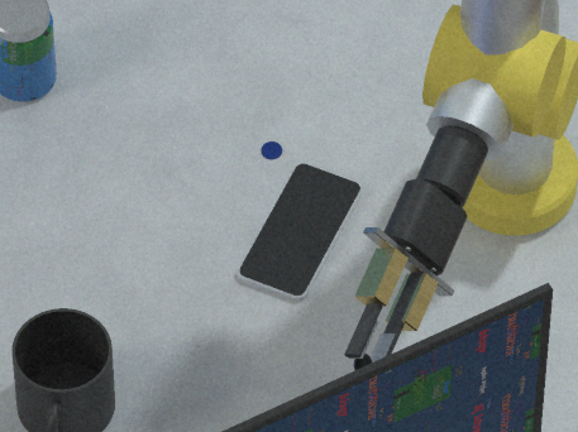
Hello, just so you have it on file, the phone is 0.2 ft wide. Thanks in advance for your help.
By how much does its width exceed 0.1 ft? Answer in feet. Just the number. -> 0.1
